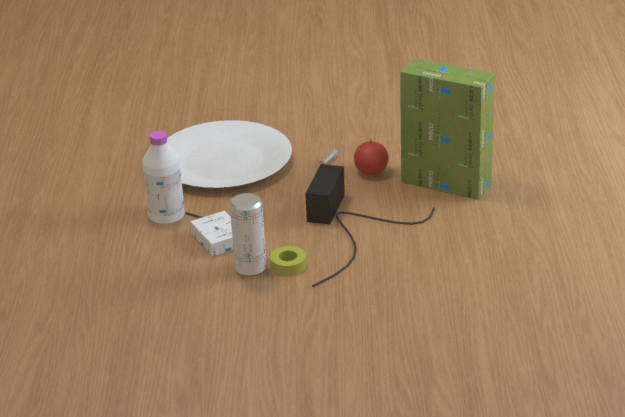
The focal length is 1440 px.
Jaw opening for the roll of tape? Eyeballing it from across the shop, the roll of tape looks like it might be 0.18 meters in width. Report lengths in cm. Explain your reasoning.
Distance from the camera ≈ 239.8 cm
Endpoints: (270, 260), (305, 260)
Size in the image = 305 - 270 = 35 px
True size = distance from the camera * size in the image / focal length = 239.8 * 35 / 1440 = 5.8 cm
